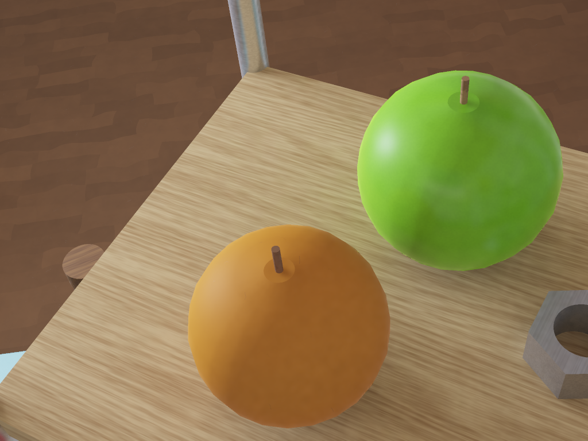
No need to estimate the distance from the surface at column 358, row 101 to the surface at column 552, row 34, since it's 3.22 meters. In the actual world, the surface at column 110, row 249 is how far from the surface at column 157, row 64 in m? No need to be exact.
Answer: 3.25
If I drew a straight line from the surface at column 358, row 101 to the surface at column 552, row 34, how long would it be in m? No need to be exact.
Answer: 3.22
